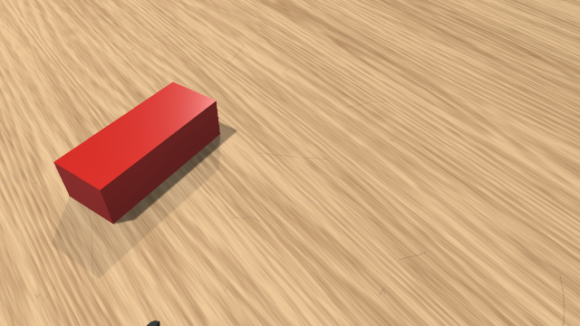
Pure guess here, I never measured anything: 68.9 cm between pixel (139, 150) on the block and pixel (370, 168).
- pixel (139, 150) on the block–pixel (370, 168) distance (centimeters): 11.3
